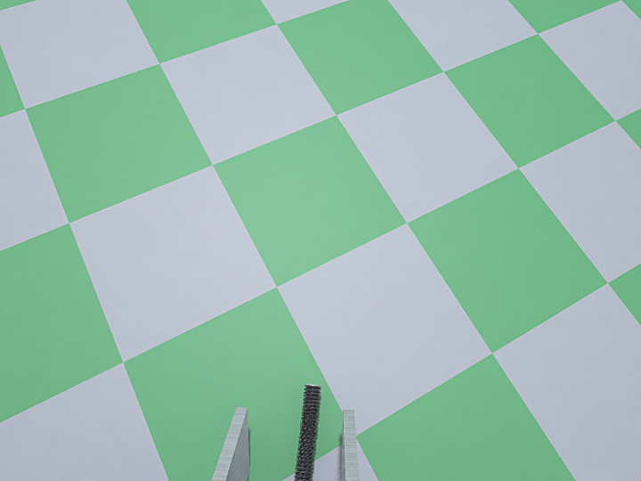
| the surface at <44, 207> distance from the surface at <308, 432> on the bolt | 5 inches |
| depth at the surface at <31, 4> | 8 inches |
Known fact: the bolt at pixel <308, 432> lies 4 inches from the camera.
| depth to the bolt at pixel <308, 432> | 4 inches |
